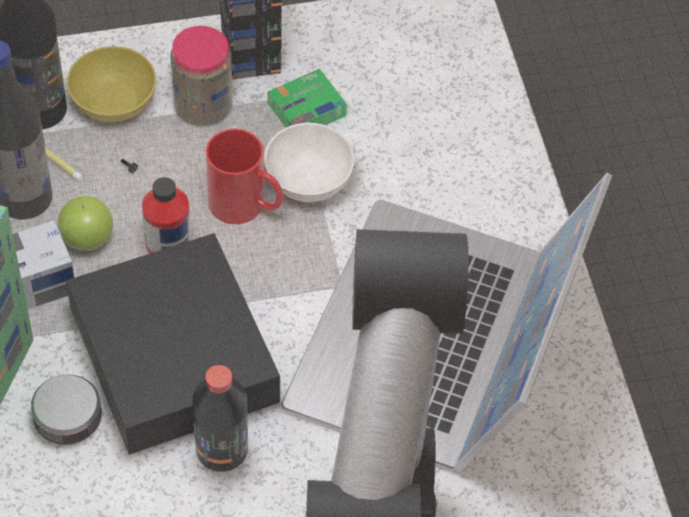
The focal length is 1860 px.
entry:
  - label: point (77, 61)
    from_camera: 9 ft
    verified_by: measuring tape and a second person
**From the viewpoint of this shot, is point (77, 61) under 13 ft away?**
Yes

